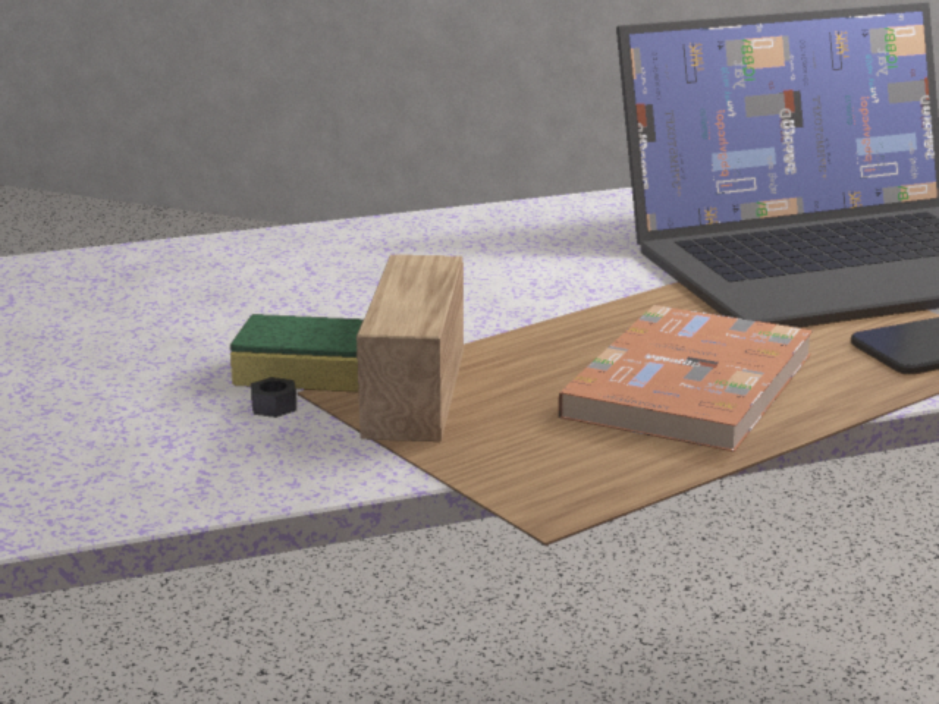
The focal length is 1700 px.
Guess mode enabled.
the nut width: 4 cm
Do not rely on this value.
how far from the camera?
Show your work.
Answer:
Real size ≈ 3.2 cm
Edge pixels: (251, 397), (295, 397)
Apparent size = 295 − 251 = 44 px
Depth = focal length × real size ÷ apparent size = 1700 × 3.2 ÷ 44 = 123.6 cm
